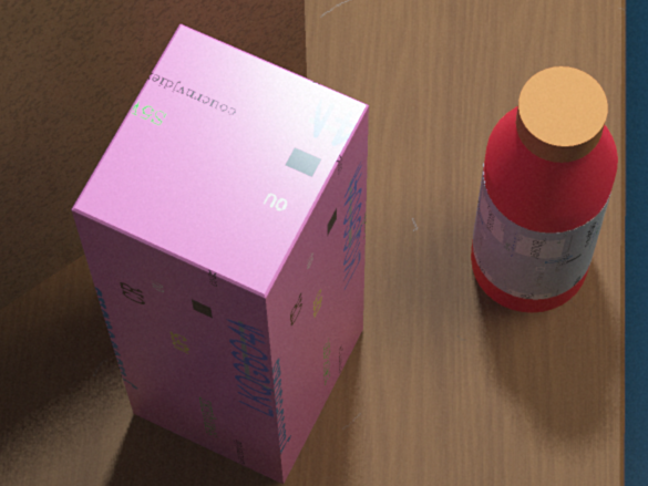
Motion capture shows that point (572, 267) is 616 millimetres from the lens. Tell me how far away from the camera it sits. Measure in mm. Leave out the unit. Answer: 616
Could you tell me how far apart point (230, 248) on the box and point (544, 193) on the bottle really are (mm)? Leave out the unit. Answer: 120
